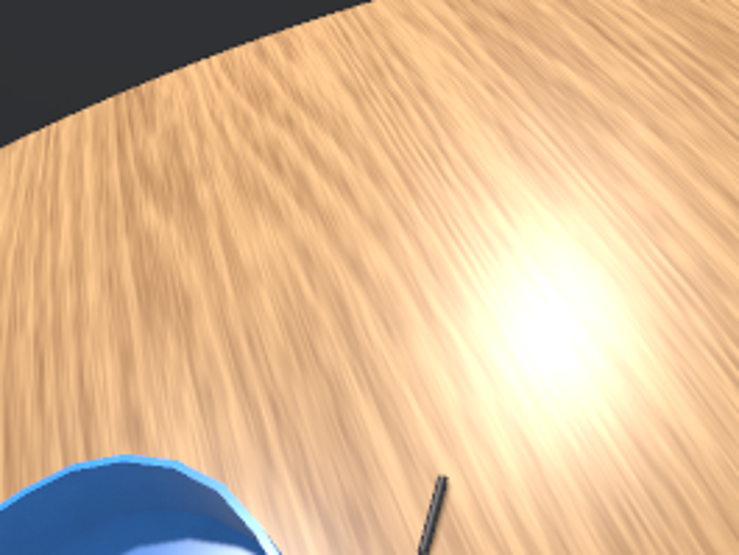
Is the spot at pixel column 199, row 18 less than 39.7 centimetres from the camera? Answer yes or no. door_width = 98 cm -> no
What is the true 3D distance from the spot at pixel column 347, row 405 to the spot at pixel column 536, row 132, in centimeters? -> 15.6
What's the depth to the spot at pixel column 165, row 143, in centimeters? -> 40
